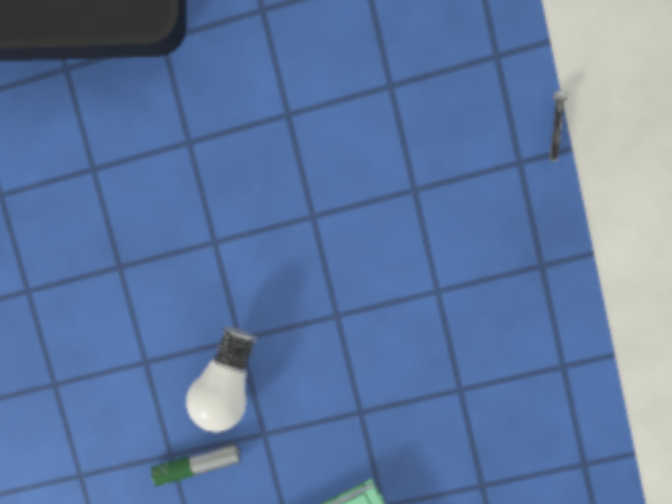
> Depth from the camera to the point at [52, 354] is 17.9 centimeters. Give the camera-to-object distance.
17.9 centimeters
